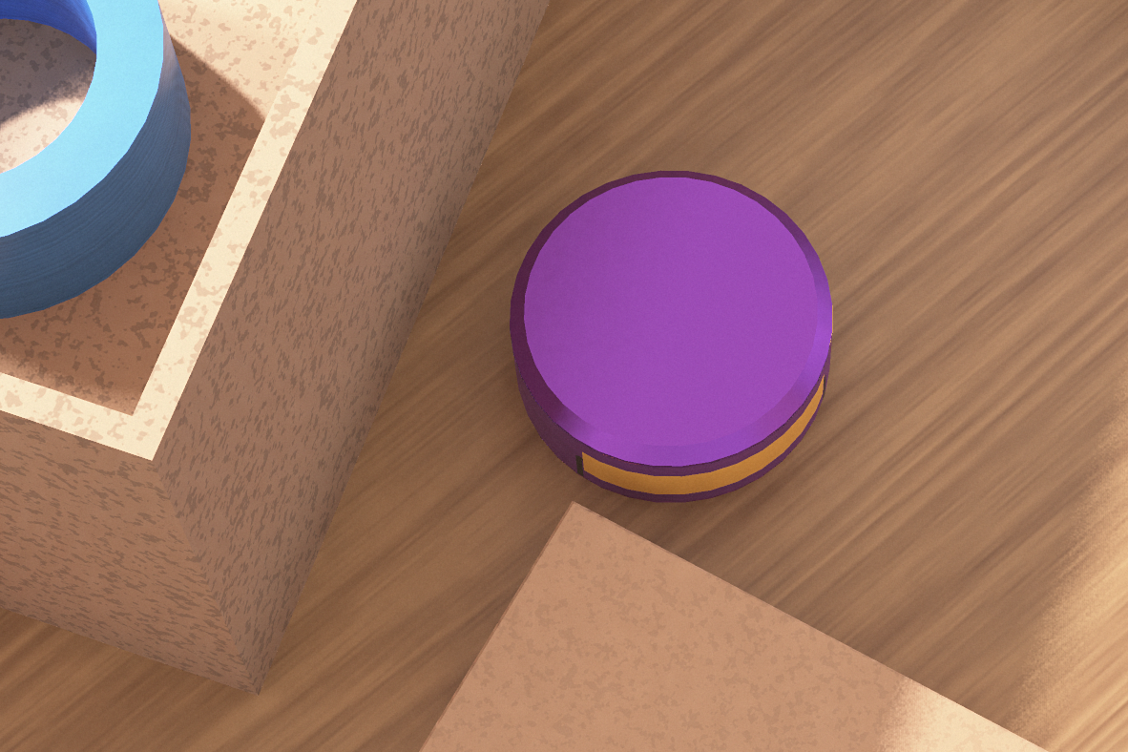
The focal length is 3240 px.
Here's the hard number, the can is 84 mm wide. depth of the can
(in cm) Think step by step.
True size ≈ 8.4 cm (your figure)
Opposite edges: (511, 336), (831, 336)
Size in pixels = 831 − 511 = 320 px
Depth = focal length × true size / size in pixels = 3240 × 8.4 / 320 = 85.0 cm
